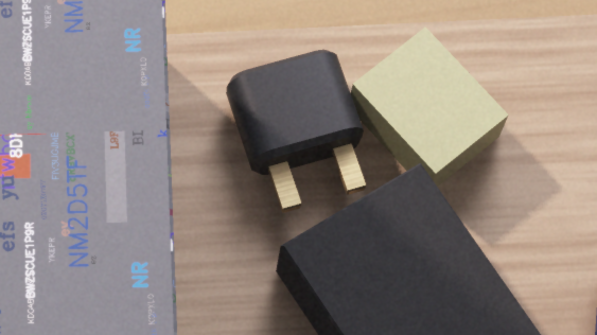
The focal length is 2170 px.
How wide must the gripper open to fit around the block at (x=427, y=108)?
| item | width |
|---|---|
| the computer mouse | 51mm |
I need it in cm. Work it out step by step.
Depth ≈ 71.0 cm
Opposite edges: (382, 61), (472, 158)
Span in pixels = √((472 − 382)² + (158 − 61)²) = 132 px
Real span = depth × span in pixels / focal length = 71.0 × 132 / 2170 = 4.3 cm
